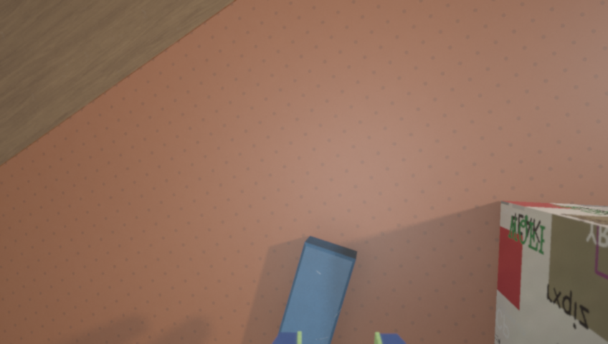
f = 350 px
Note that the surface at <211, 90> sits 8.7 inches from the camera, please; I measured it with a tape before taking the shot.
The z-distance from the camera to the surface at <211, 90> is 8.7 inches.
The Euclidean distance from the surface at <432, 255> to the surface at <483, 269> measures 1.1 inches.
